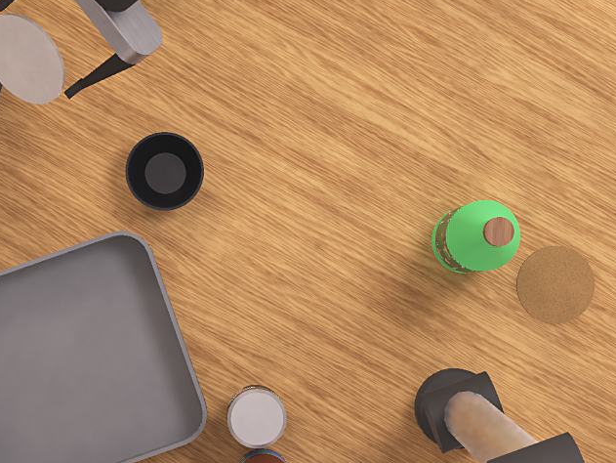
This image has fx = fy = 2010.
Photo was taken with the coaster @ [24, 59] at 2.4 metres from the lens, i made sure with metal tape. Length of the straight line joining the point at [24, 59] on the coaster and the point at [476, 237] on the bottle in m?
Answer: 0.59 m
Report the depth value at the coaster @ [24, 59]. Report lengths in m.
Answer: 2.4 m
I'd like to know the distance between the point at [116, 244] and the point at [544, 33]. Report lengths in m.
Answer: 0.65 m
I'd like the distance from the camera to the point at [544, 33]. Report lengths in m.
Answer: 2.76 m
